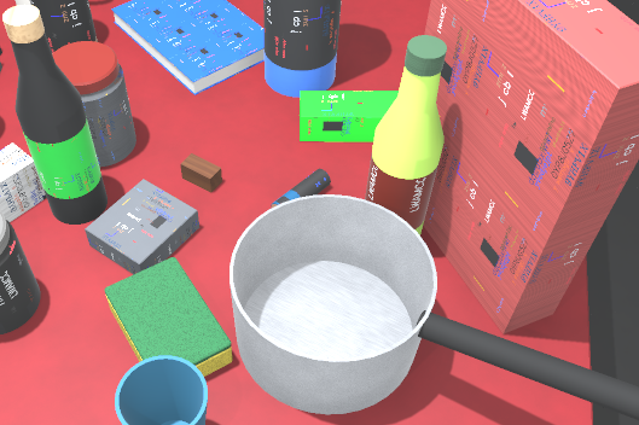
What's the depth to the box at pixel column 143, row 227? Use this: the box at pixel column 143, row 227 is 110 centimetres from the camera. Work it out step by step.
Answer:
Distance: about 110.0 cm (as stated)
There's nothing to calculate: the depth is 110.0 cm.
